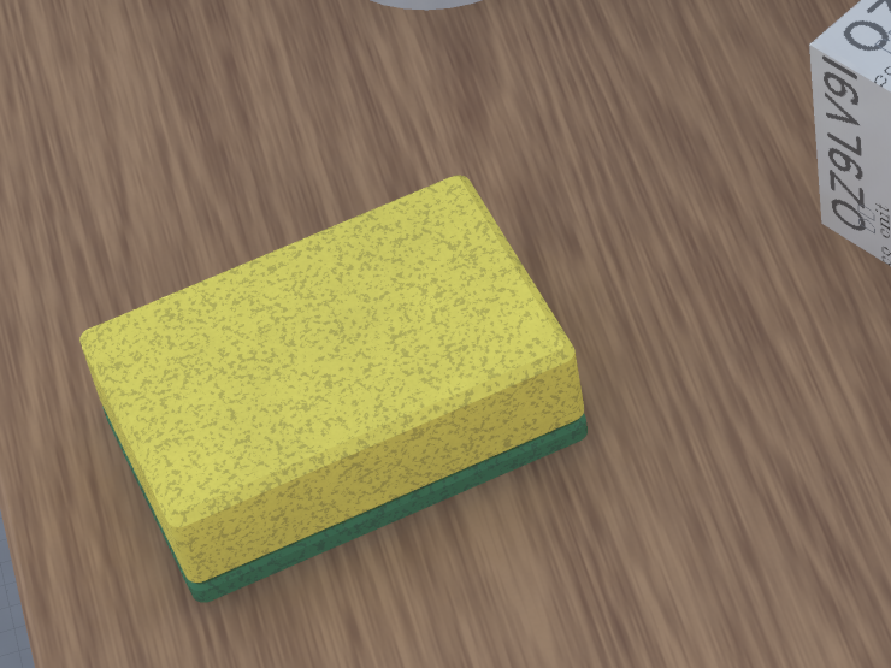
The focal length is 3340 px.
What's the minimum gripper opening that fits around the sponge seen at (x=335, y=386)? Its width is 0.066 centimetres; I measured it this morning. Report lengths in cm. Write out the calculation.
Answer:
0.066 centimetres can't be right, so I'll go by the picture.
Distance from the camera ≈ 67.2 cm
Edge pixels: (281, 248), (399, 519)
Apparent size = √((399 - 281)² + (519 - 248)²) = 296 px
Actual size = distance from the camera · apparent size / focal length = 67.2 · 296 / 3340 = 6.0 cm
